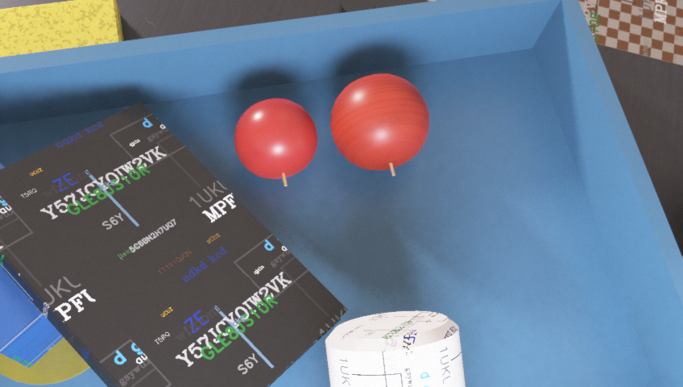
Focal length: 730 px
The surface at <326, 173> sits 59 cm from the camera.
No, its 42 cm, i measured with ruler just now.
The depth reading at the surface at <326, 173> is 42 cm.
